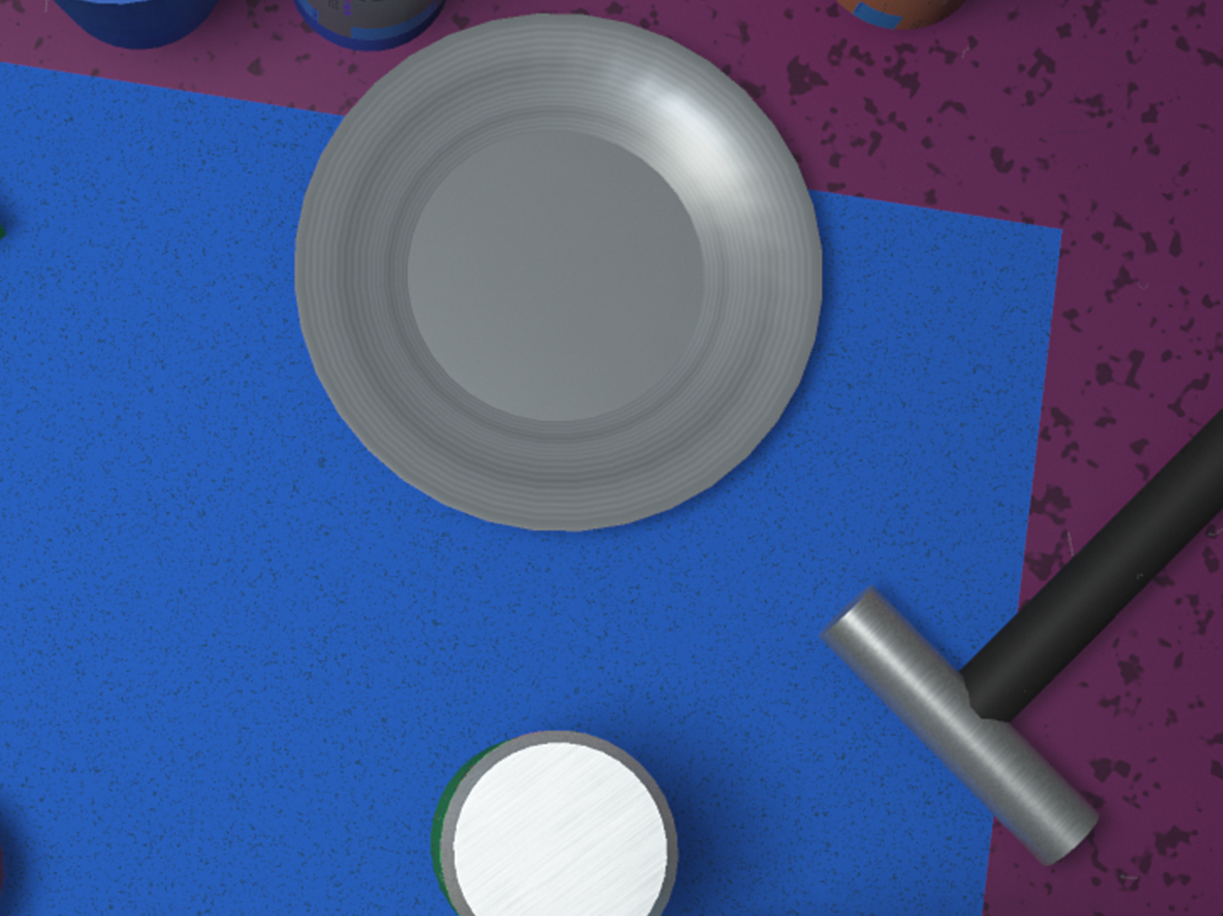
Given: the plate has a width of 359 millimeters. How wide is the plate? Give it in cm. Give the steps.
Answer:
Real size = 35.9 cm (as stated)
No estimate is needed, so the answer is 35.9 cm.
